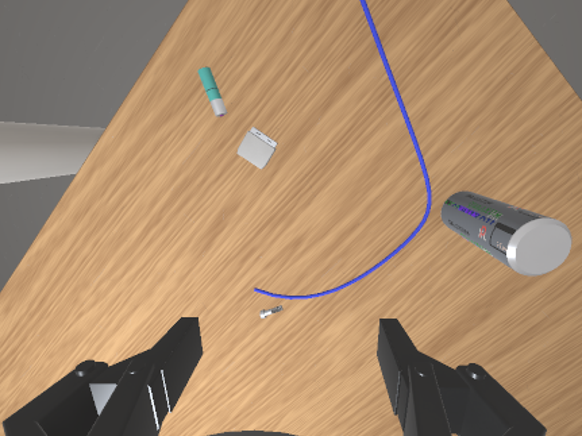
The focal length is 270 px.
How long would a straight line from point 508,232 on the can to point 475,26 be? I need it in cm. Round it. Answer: 23
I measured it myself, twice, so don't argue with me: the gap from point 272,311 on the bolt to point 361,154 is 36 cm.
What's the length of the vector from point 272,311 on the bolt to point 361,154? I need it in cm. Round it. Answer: 36
